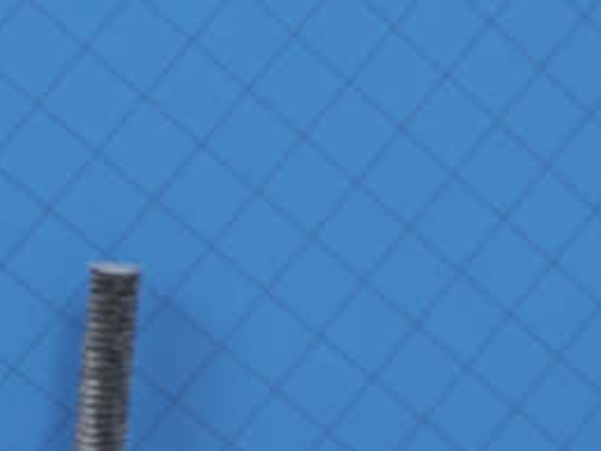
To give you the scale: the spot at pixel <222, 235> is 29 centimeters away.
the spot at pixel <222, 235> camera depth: 29 centimeters
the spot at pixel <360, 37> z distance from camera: 29 centimeters
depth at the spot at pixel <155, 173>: 29 centimeters
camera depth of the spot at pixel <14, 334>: 28 centimeters
